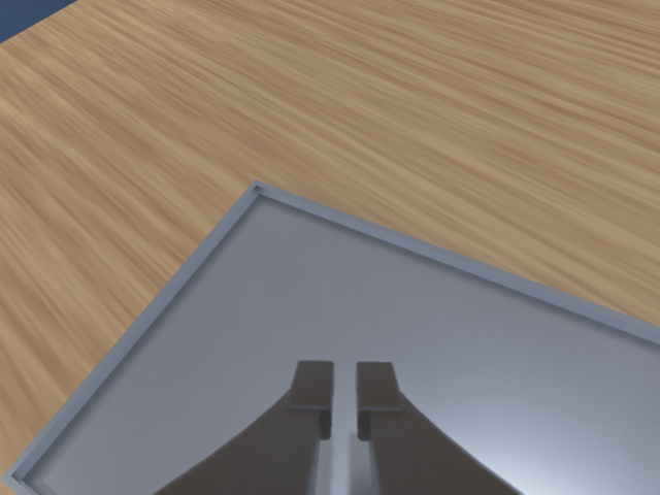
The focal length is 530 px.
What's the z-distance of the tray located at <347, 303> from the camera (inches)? 9.8 in
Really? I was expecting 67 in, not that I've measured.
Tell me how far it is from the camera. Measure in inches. 9.8 in
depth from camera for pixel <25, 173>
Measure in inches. 13.7 in
